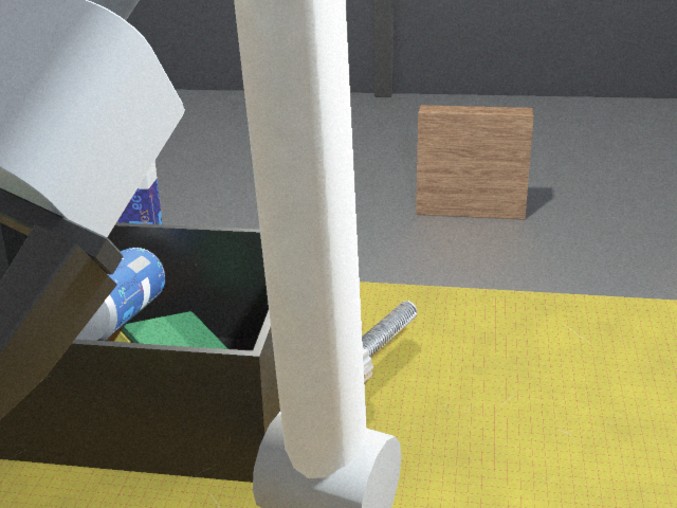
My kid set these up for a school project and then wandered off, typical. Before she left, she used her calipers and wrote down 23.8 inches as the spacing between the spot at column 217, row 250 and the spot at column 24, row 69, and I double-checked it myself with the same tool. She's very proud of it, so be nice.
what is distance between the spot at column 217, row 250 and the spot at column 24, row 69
23.8 inches
